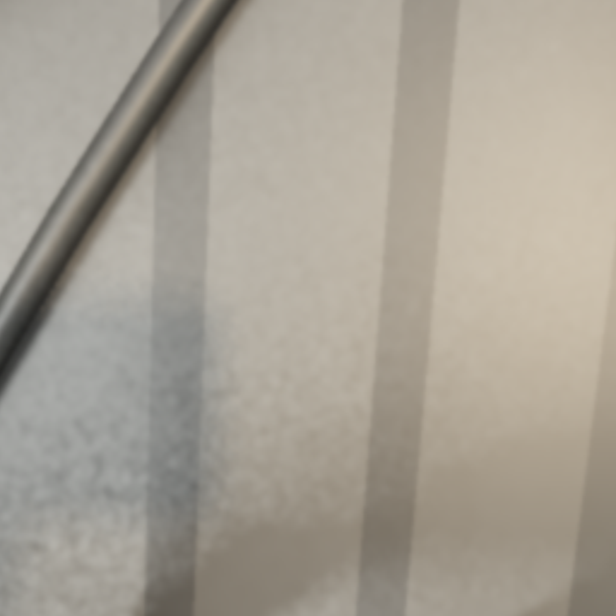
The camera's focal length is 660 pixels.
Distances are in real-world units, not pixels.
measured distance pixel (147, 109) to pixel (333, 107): 3.1 centimetres
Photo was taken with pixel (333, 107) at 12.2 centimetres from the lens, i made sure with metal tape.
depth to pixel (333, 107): 12.2 centimetres
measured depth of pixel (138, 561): 12.4 centimetres
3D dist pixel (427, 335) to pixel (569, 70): 5.1 centimetres
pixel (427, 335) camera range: 12 centimetres
